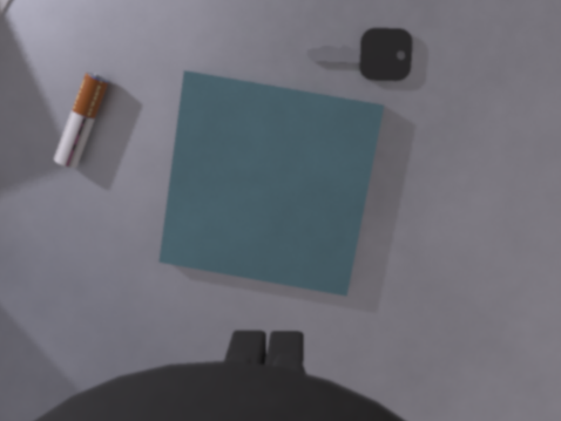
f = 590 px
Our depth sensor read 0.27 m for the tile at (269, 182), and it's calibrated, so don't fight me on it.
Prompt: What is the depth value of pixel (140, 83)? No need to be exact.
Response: 0.27 m

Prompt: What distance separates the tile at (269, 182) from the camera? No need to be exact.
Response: 0.27 m

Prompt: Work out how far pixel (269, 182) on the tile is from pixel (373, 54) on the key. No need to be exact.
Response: 0.07 m

